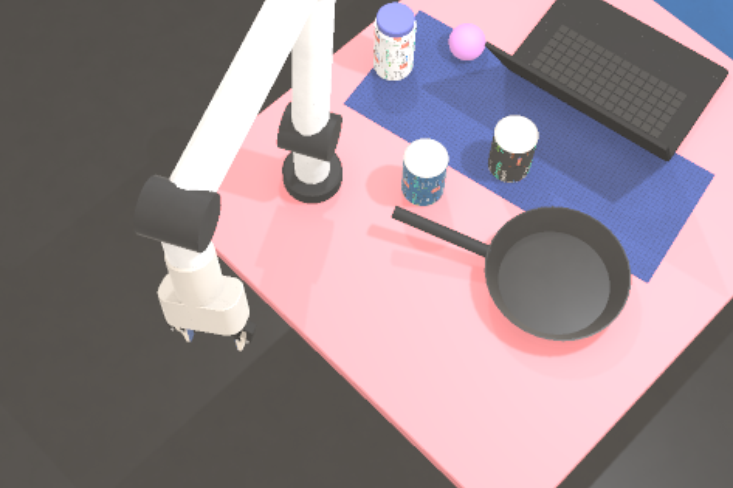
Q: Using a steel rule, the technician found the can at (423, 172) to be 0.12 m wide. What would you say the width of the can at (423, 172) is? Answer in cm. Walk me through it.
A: Actual size ≈ 12.0 cm (from the question)
Answer: 12.0 cm
